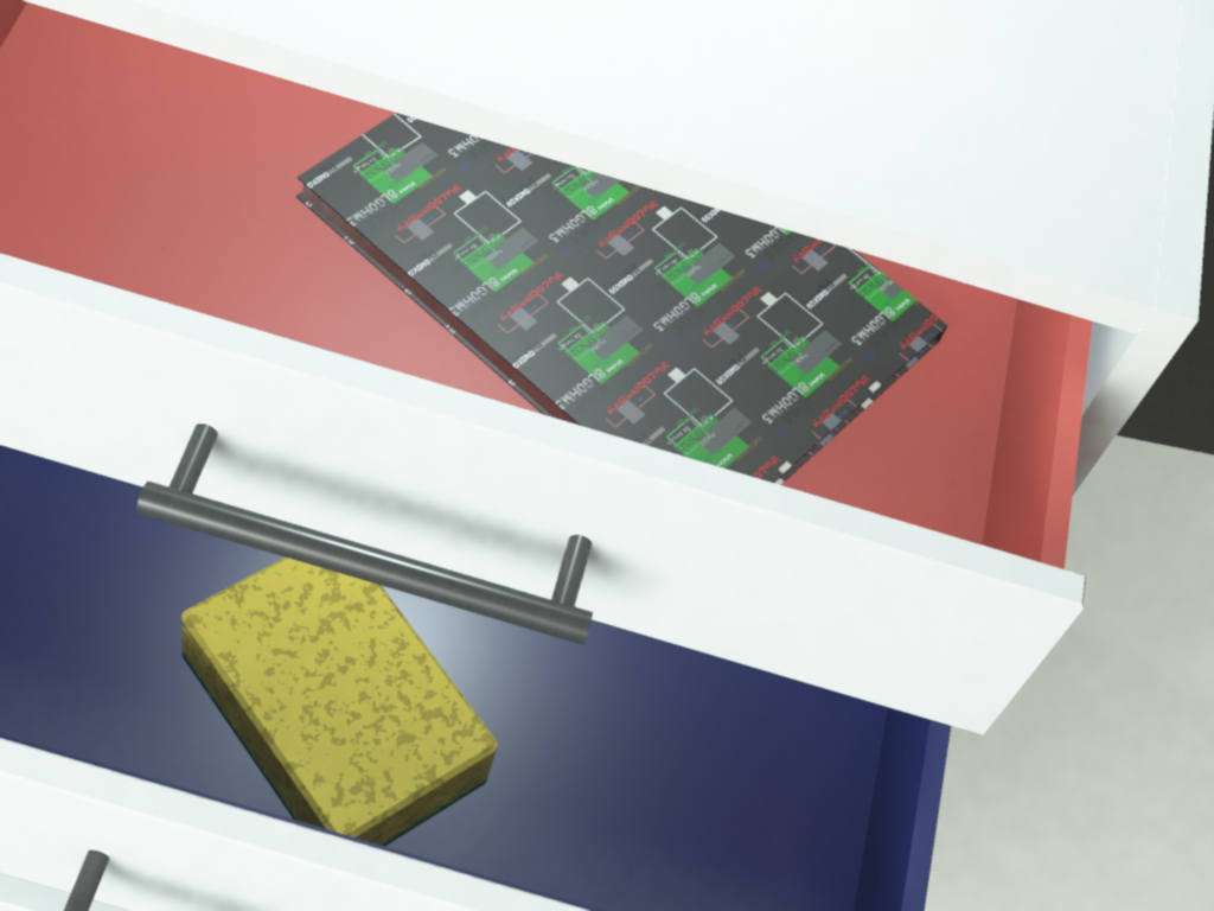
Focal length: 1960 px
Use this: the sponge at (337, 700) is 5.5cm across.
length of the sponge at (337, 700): 8.2cm
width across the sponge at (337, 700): 5.5cm
